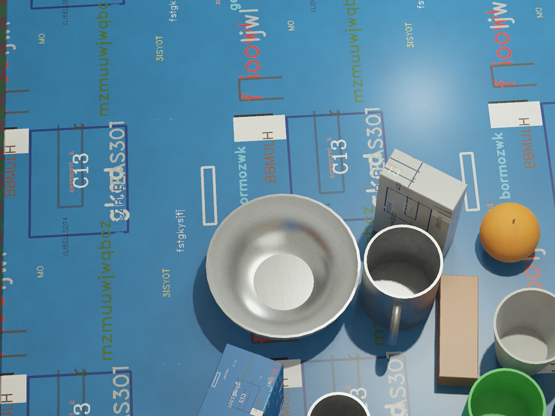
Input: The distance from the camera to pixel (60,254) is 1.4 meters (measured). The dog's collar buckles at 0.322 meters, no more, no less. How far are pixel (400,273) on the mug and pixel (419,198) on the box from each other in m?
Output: 0.11
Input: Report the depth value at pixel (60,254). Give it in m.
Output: 1.4
